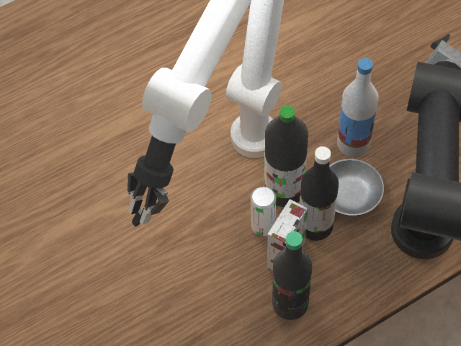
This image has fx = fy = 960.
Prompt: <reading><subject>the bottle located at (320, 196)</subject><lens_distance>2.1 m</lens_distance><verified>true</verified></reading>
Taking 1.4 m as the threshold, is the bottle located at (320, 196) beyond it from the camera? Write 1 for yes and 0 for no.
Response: 1

